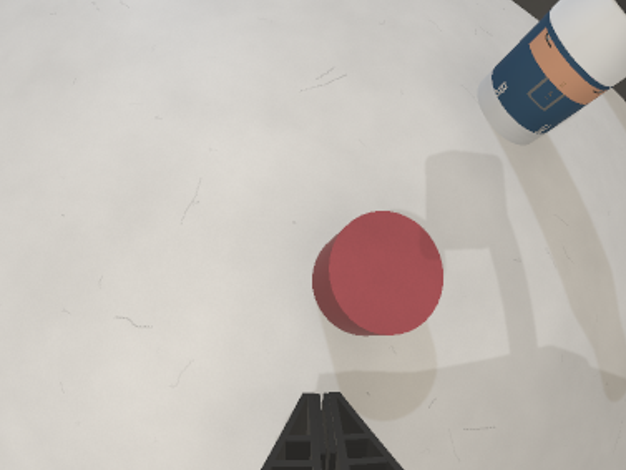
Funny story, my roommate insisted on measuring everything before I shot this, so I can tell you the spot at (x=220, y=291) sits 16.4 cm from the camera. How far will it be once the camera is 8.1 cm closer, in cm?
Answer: 8.3
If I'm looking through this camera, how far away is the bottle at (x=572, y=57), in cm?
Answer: 15.2
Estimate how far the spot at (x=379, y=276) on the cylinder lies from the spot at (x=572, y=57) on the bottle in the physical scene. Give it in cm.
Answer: 15.2
